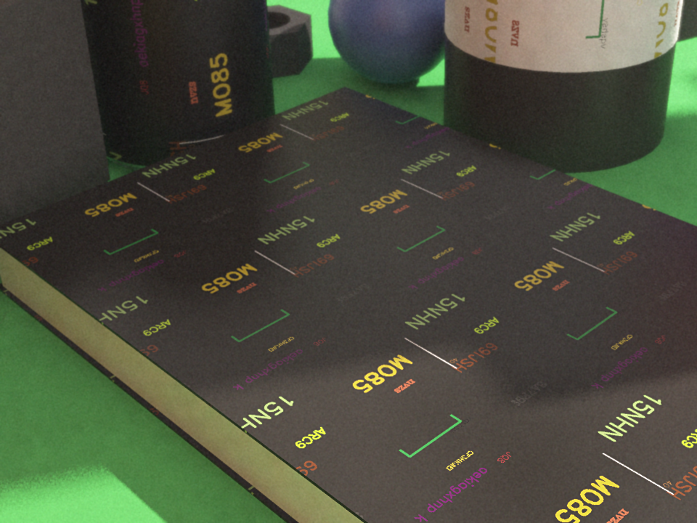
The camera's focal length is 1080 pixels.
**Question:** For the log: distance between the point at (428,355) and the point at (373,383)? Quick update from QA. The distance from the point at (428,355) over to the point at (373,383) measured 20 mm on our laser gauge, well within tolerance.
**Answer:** 20 mm.

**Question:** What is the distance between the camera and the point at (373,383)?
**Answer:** 298 mm.

